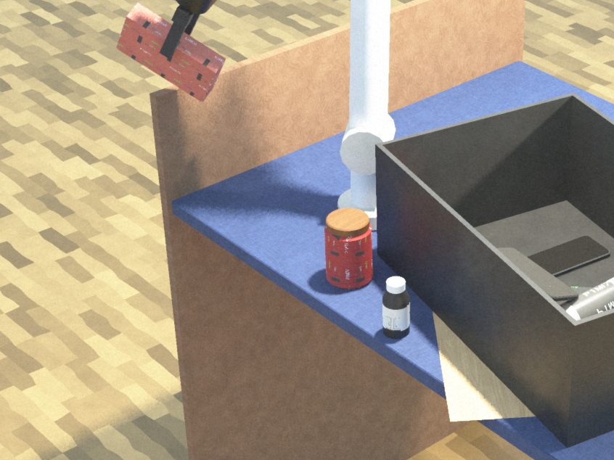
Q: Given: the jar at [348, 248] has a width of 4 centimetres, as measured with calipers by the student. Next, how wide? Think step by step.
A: Real size ~ 4.0 cm, as given
So the width is 4.0 cm.
